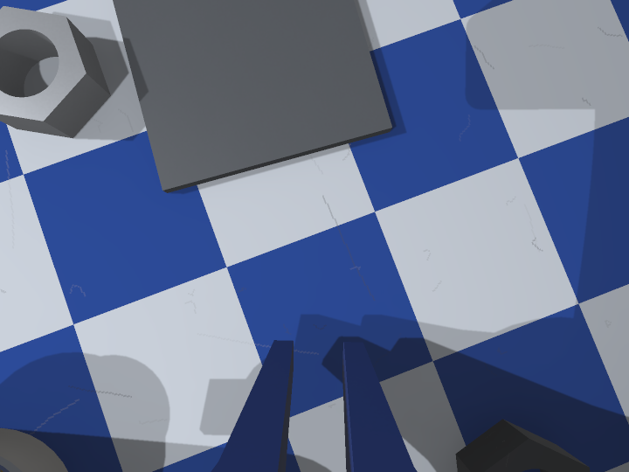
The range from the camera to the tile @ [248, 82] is 144 millimetres.
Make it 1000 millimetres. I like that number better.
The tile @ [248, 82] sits 144 millimetres from the camera.
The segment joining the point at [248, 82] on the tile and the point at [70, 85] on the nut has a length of 52 millimetres.
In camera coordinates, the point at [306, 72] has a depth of 145 millimetres.
